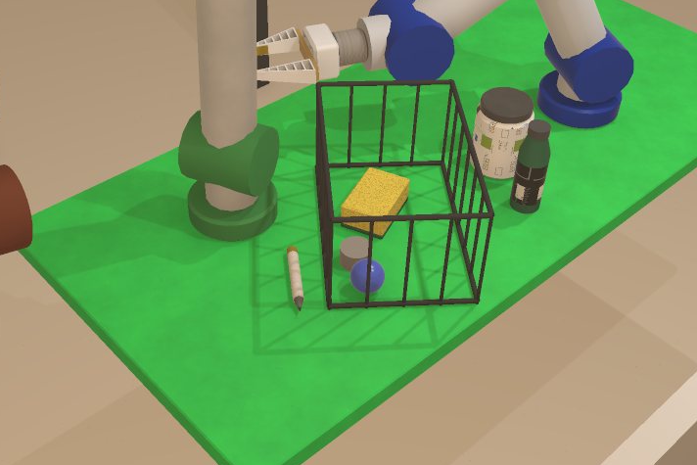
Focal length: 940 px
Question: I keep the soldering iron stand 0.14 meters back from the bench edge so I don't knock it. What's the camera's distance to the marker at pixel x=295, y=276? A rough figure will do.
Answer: 1.19 meters

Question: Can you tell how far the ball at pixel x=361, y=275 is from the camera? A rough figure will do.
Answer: 1.16 meters

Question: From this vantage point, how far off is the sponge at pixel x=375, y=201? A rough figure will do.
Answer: 1.27 meters

